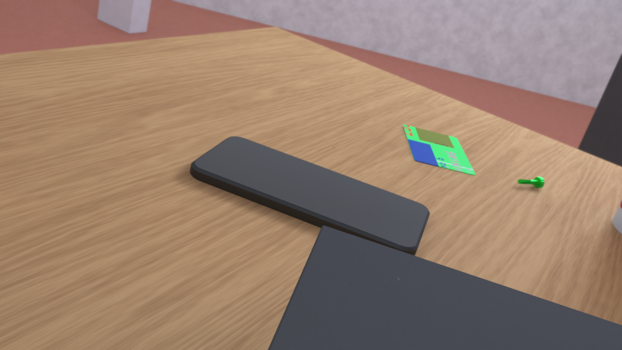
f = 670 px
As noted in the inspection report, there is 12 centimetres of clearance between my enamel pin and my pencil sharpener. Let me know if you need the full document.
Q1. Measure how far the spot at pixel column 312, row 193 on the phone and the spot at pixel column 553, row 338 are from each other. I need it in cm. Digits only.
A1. 21.2

